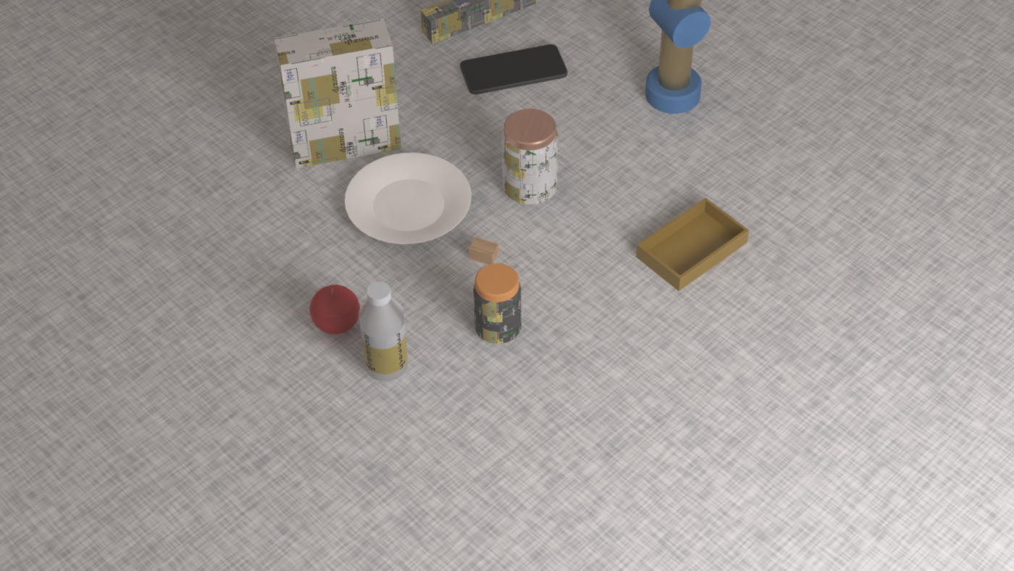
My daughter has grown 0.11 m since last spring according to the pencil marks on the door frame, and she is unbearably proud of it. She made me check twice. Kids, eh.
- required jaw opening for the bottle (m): 0.06
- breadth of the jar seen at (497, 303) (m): 0.06
